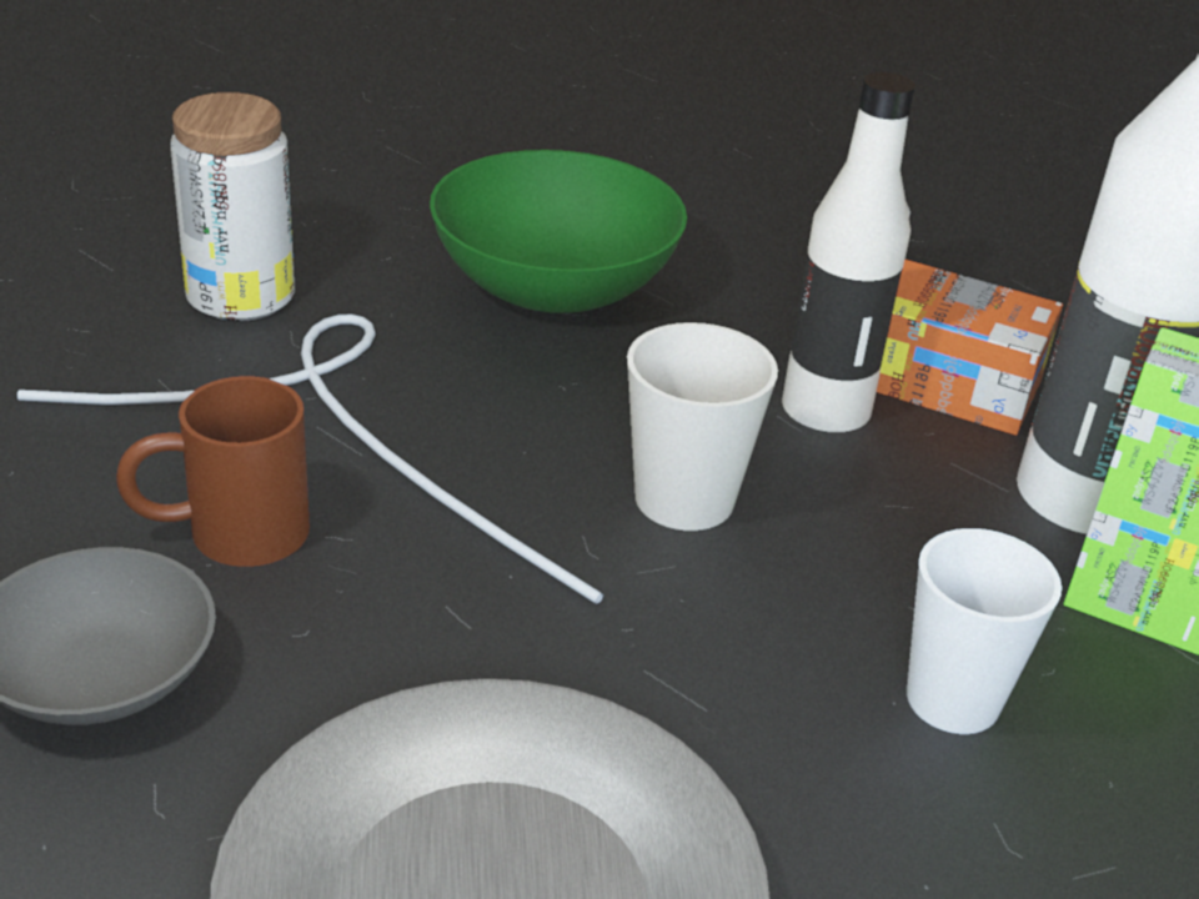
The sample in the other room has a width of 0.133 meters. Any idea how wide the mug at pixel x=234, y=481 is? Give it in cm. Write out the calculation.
Depth ≈ 84.6 cm
Edge pixels: (117, 478), (305, 468)
Apparent size = √((305 - 117)² + (478 - 468)²) = 188 px
Focal length ≈ 1540 px
Physical size = depth · apparent size / focal length = 84.6 · 188 / 1540 = 10.3 cm
